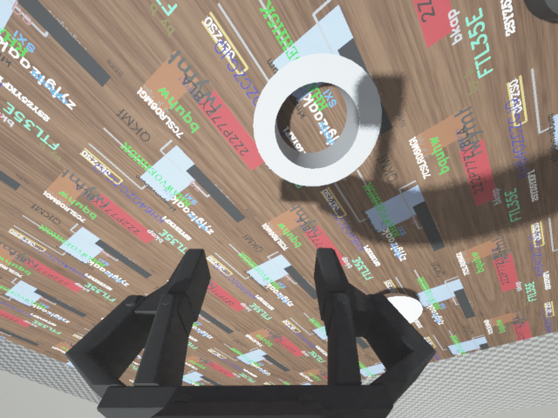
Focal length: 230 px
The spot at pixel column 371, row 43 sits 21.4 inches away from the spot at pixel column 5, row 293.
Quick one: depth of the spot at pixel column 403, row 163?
About 8.1 inches
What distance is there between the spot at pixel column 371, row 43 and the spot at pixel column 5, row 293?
21.4 inches
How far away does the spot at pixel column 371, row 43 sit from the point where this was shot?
About 6.3 inches
